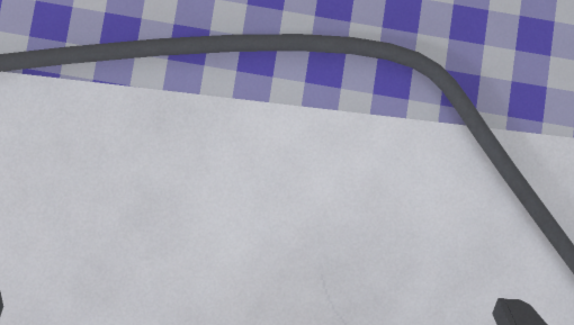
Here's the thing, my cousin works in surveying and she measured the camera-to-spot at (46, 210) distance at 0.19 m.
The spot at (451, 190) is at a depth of 0.207 m.
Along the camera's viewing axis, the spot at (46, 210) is 0.19 m out.
